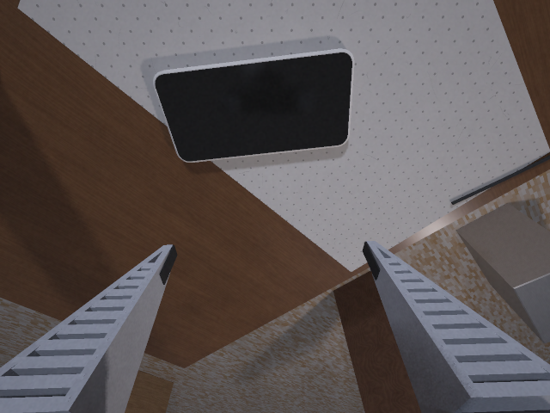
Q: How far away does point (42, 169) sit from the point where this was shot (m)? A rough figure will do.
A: approximately 0.22 m
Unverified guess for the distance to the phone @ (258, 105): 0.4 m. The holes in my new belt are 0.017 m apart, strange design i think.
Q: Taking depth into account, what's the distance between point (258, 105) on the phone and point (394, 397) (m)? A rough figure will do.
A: approximately 1.36 m
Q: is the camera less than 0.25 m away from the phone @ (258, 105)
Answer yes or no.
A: yes
